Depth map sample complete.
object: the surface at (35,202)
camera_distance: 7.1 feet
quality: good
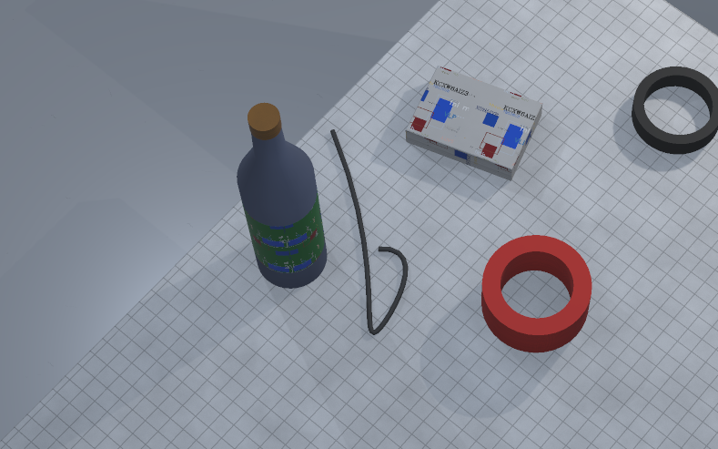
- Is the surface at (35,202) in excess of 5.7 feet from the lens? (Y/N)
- Y.
